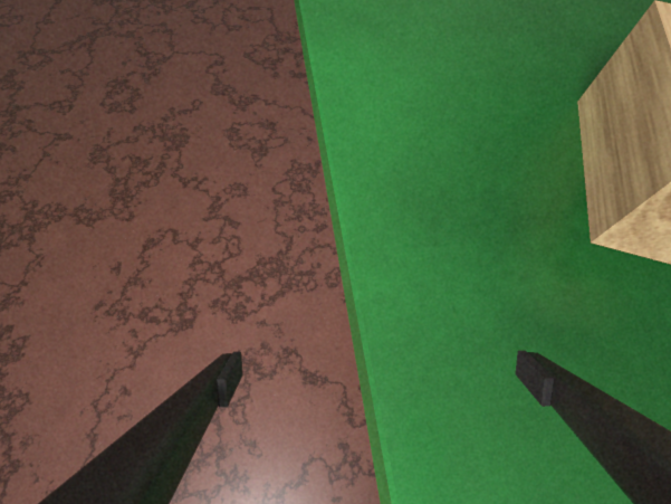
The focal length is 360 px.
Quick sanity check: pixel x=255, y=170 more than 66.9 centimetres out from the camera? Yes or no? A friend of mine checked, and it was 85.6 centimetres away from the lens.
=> Yes
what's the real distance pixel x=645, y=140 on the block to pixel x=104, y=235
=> Roughly 85.1 centimetres
